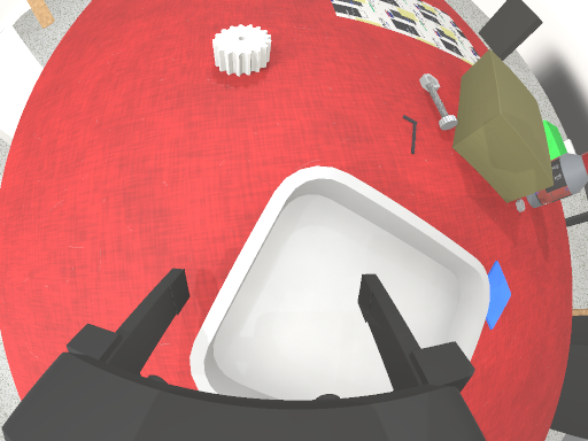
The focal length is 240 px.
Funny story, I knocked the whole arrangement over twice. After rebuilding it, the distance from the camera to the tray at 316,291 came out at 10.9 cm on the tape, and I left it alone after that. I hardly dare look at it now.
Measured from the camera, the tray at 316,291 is 10.9 cm away.
